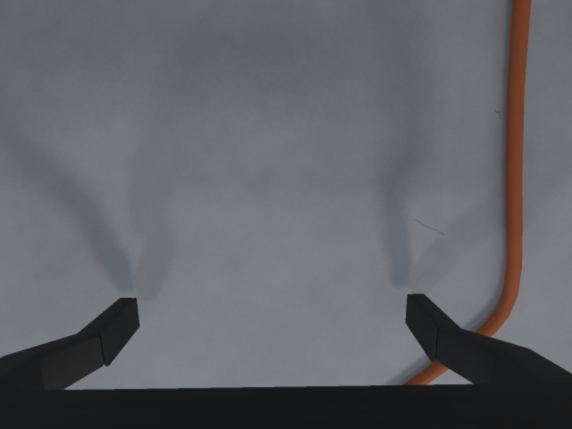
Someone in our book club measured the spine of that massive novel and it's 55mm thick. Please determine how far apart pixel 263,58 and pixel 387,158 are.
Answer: Roughly 60mm
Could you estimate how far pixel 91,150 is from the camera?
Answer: Roughly 130mm
